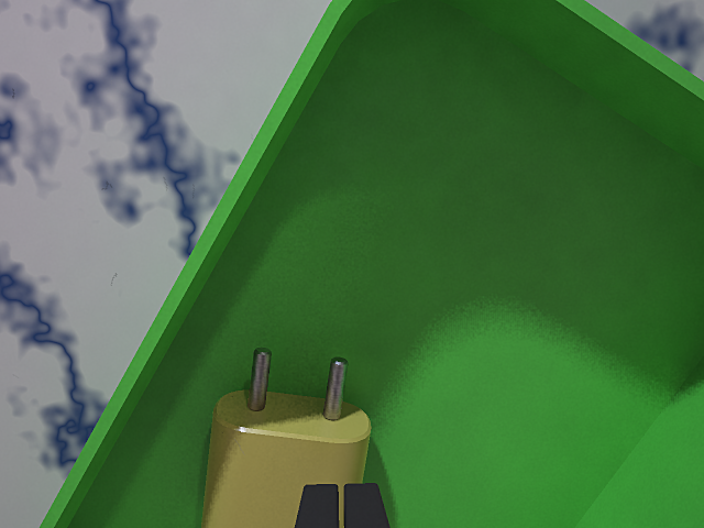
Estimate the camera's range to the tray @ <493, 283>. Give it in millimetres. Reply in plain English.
159 mm.
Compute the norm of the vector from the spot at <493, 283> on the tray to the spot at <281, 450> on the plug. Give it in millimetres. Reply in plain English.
My estimate is 68 mm.
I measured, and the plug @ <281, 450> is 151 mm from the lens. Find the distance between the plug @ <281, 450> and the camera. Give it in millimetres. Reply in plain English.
I'll go with the given 151 mm.
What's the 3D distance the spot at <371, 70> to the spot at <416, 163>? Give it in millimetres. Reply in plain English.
It comes to 26 mm.
